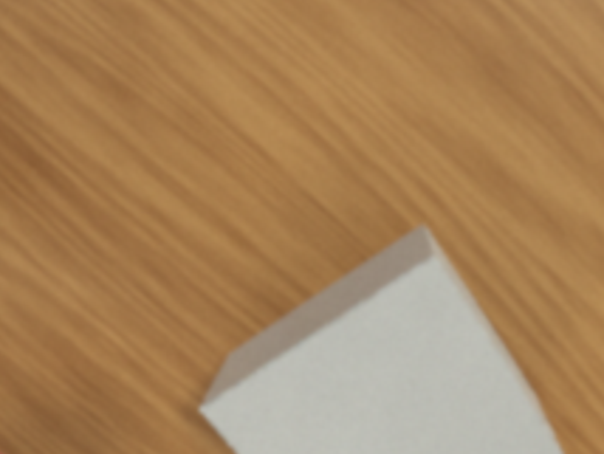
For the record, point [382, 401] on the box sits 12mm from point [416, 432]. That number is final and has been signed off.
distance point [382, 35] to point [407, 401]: 95mm
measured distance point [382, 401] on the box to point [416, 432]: 12mm
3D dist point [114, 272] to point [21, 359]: 50mm
